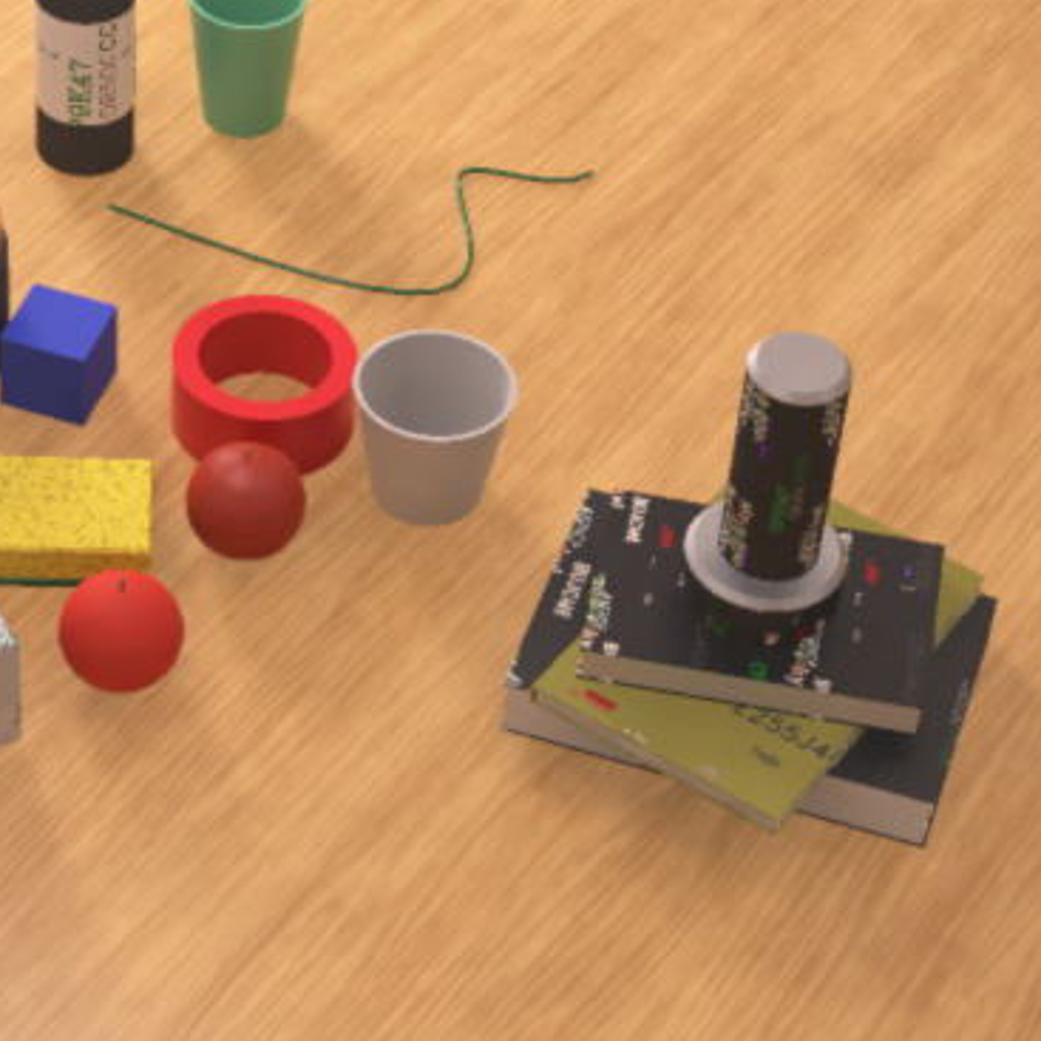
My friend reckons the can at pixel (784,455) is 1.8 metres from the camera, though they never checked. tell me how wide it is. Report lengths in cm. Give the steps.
Distance ~ 191.2 cm
Edge pixels: (734, 448), (835, 466)
Size in pixels = sqrt((835 - 734)**2 + (466 - 448)**2) = 103 px
Focal length ~ 3820 px
Real size = distance * size in pixels / focal length = 191.2 * 103 / 3820 = 5.2 cm
